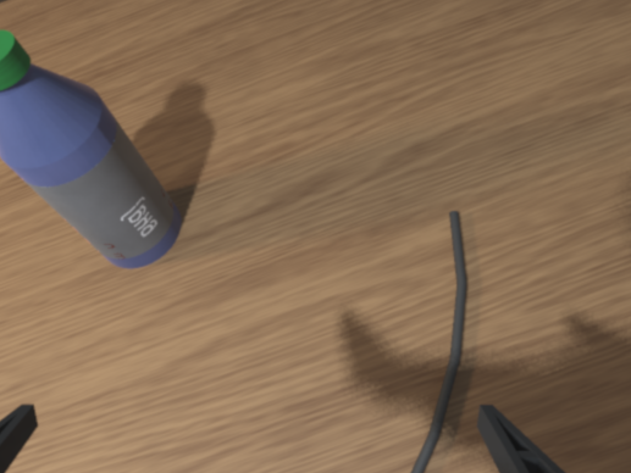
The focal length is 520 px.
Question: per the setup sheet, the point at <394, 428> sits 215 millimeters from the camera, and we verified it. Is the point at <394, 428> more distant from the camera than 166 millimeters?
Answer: Yes.

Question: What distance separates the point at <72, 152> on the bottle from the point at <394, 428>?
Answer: 175 millimeters.

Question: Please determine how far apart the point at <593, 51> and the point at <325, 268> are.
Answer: 199 millimeters.

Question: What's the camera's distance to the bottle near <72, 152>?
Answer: 209 millimeters.

